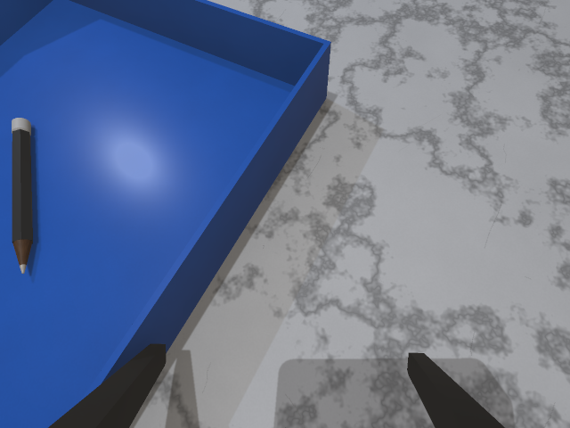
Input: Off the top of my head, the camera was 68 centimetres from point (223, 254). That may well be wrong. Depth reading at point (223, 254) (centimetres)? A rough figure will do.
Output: About 15 centimetres.
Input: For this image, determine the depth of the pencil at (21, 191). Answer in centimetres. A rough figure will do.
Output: About 16 centimetres.
